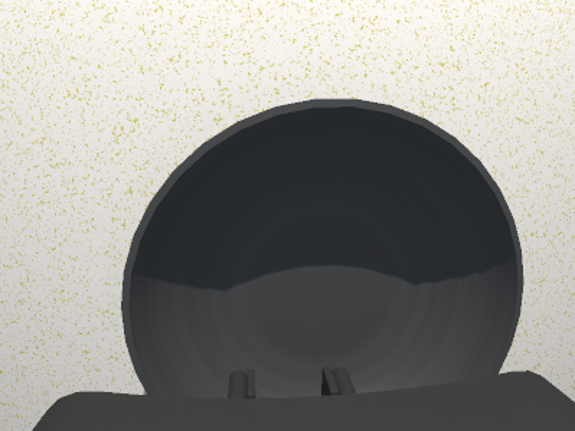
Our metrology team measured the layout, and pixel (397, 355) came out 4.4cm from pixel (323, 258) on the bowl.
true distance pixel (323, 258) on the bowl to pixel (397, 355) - 4.4cm
